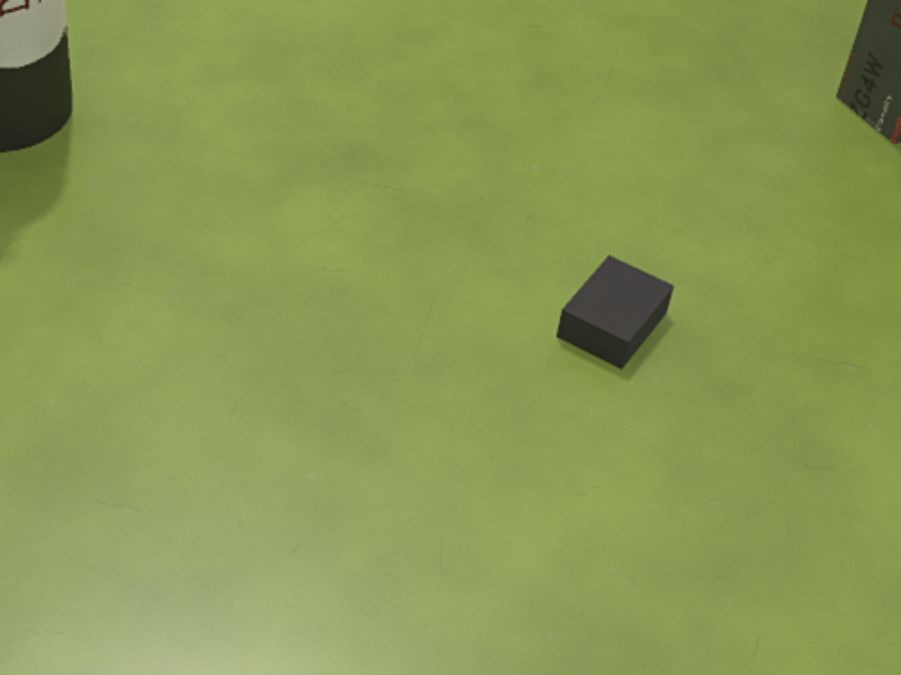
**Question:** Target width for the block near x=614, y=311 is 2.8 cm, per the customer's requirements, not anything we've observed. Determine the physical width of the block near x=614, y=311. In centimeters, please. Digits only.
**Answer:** 3

